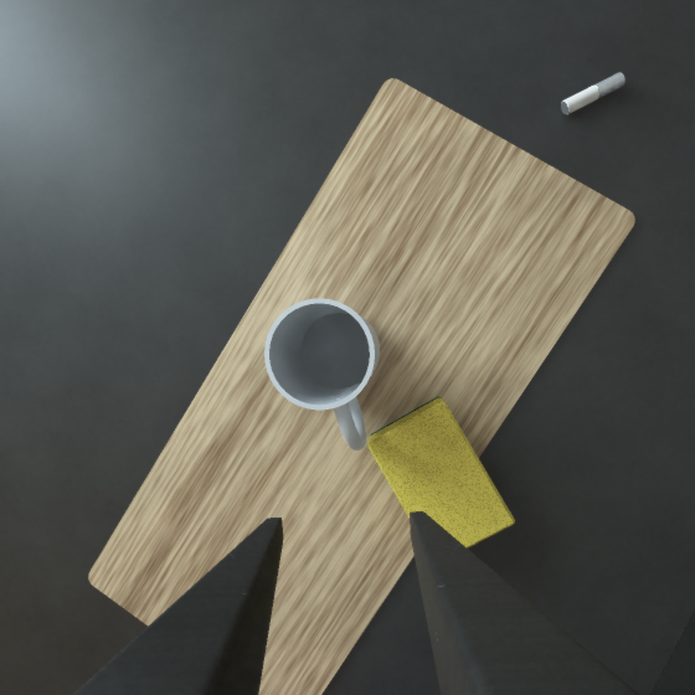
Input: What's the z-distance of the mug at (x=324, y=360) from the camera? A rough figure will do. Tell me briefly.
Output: I'd say 0.35m.
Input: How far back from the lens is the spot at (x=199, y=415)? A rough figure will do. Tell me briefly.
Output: 0.36m.
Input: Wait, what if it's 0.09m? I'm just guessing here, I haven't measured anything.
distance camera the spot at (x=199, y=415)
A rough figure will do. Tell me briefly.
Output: 0.36m, roughly.
